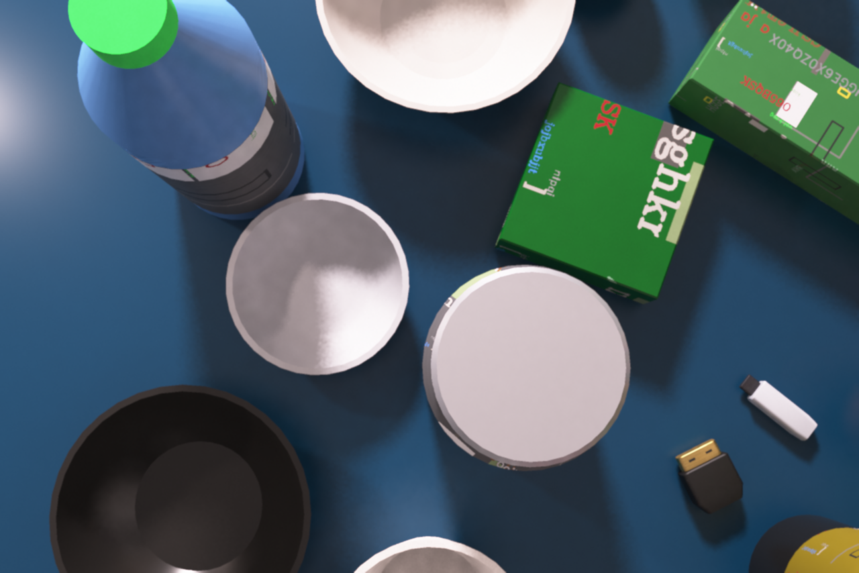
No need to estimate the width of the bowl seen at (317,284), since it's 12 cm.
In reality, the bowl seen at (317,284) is 12 cm wide.
